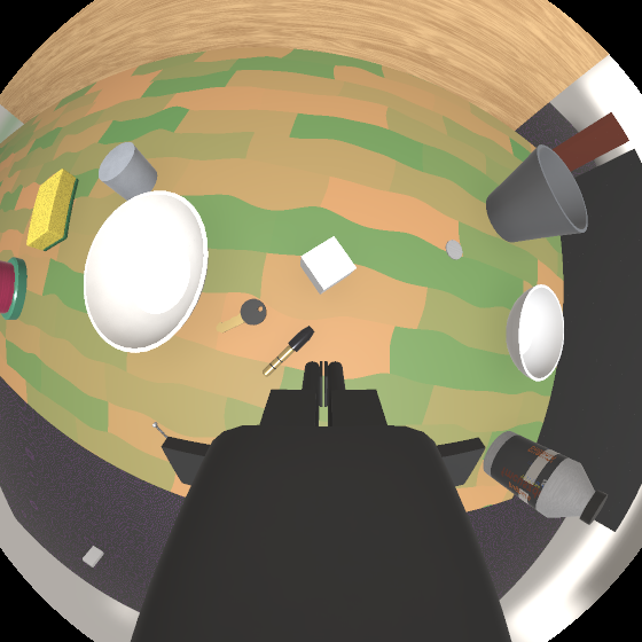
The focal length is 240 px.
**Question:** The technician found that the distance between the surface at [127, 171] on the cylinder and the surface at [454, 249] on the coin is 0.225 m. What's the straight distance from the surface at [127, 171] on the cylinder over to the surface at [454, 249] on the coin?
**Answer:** It comes to 0.225 m.

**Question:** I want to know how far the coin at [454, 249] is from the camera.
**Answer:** Depth: 0.149 m.

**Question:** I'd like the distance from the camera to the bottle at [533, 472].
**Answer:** 0.1 m from the camera.

